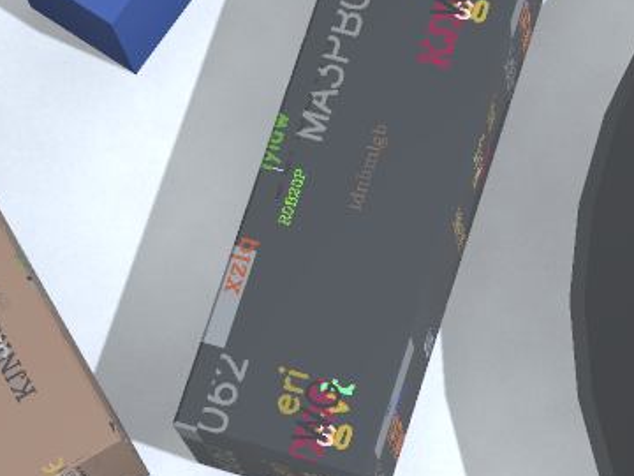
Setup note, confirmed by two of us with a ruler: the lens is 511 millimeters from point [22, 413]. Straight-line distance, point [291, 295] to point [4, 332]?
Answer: 56 millimeters.
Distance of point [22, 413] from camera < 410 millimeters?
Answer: No.
